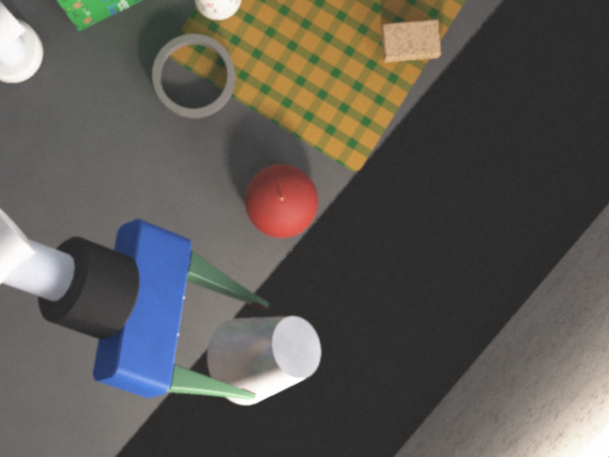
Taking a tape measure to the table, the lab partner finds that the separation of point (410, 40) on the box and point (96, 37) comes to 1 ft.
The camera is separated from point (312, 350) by 4 ft.
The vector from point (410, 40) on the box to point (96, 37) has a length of 1 ft.
